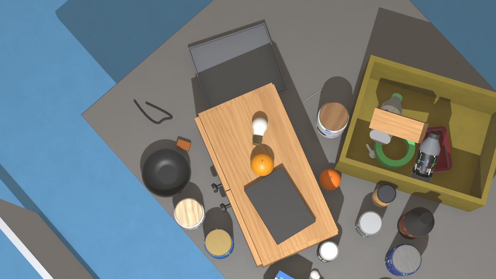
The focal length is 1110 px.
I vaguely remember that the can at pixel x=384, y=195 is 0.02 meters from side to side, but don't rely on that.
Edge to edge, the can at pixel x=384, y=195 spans 0.05 meters.
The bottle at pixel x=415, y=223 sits 2.9 meters from the camera.
